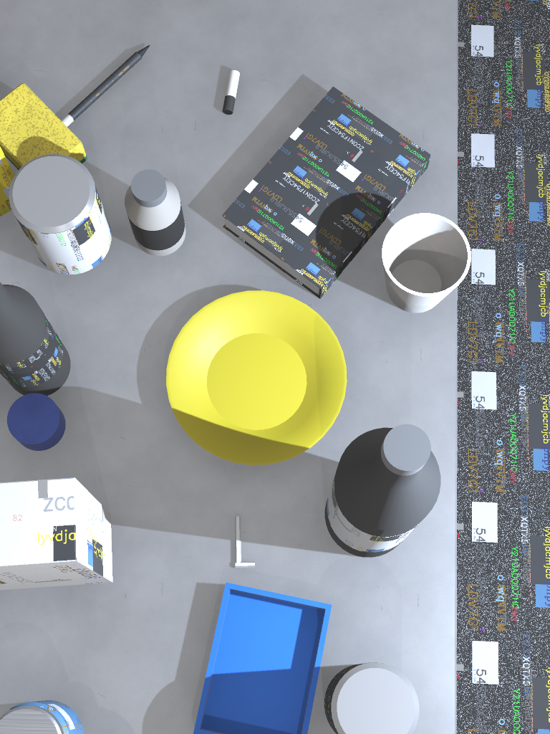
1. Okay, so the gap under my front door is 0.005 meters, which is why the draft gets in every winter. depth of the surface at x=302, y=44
~1.117 meters
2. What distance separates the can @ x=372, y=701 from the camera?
~0.832 meters
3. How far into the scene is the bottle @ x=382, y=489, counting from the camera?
~0.764 meters
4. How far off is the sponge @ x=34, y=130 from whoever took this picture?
~1.053 meters
